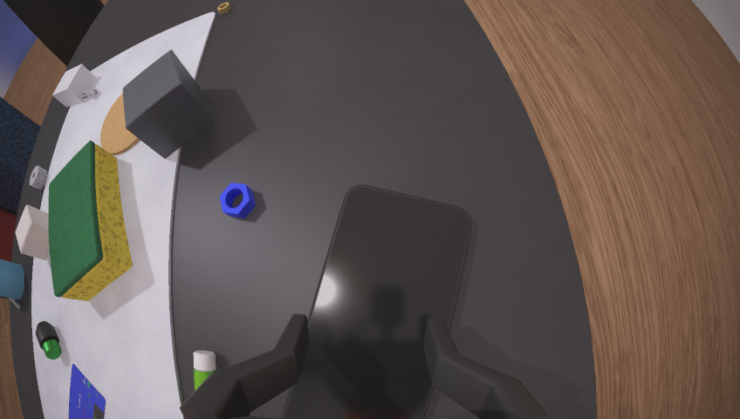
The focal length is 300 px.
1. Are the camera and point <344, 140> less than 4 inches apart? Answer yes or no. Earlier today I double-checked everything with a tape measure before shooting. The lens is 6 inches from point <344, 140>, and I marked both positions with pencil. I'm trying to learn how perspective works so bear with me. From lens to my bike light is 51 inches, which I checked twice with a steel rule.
No.
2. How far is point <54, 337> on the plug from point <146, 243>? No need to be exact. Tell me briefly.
5 inches
